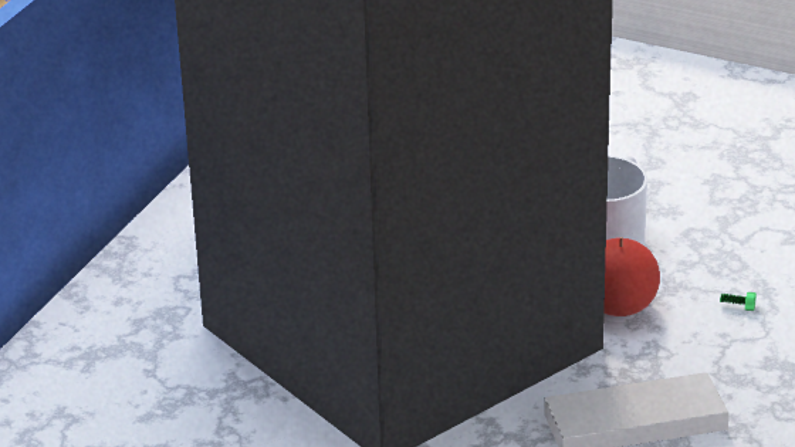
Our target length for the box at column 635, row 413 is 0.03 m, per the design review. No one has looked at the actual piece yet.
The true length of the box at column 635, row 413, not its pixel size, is 0.16 m.
